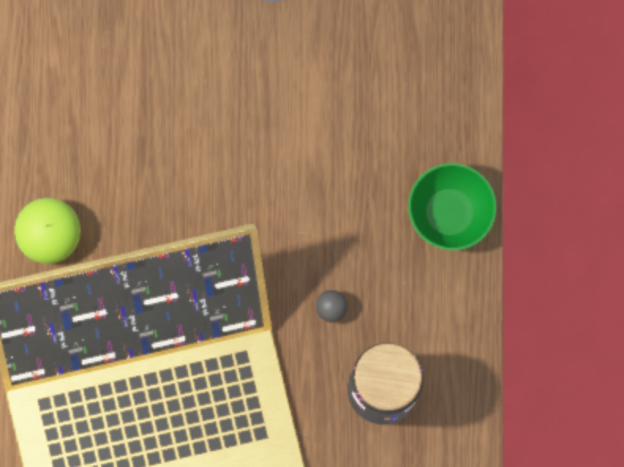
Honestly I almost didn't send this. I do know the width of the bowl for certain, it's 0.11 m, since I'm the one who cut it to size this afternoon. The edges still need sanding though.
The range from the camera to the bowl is 5.5 m.
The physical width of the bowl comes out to 0.11 m.
